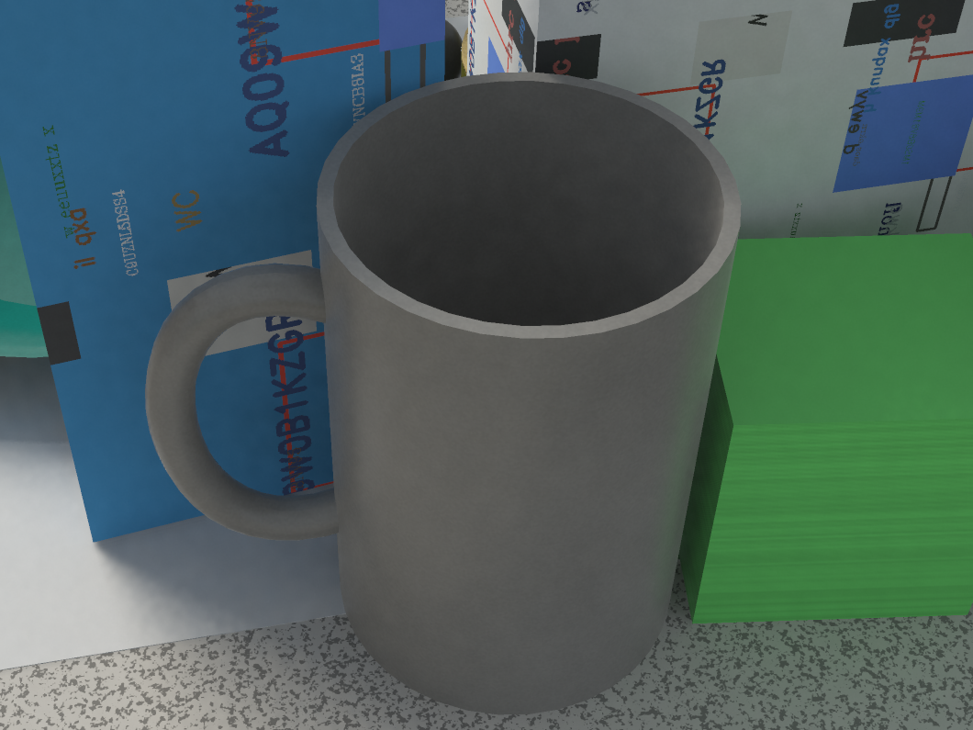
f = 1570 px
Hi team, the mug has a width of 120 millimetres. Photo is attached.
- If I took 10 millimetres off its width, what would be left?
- 110 millimetres
